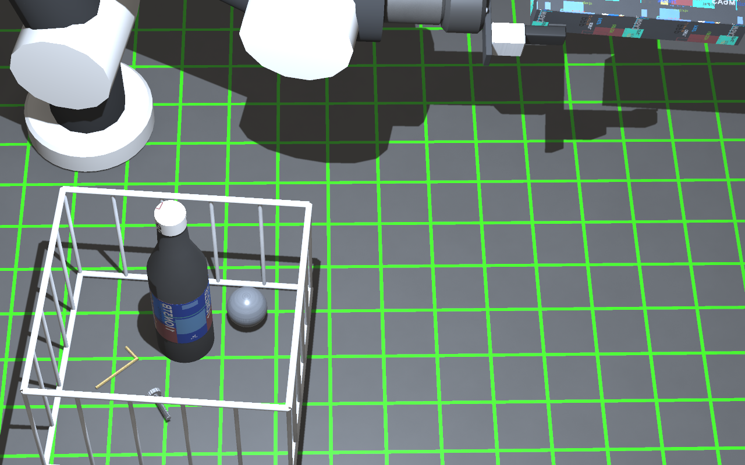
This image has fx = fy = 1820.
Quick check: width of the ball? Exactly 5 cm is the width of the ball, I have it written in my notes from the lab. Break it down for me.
Physical size = 5.0 cm (from the question)
Answer: 5.0 cm
